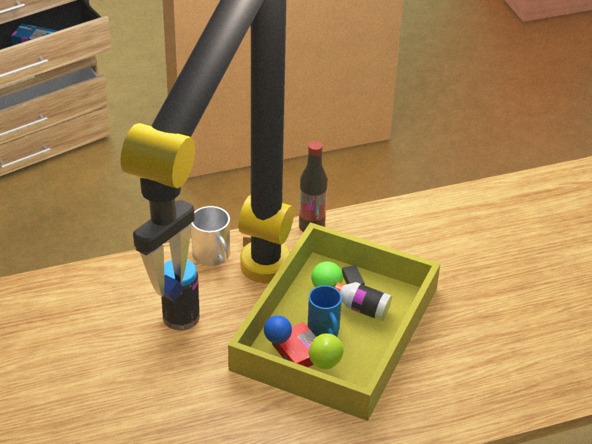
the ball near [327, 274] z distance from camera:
260 cm
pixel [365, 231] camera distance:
280 cm
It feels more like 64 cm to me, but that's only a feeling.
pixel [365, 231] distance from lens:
280 cm
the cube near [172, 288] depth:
216 cm
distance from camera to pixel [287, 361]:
241 cm
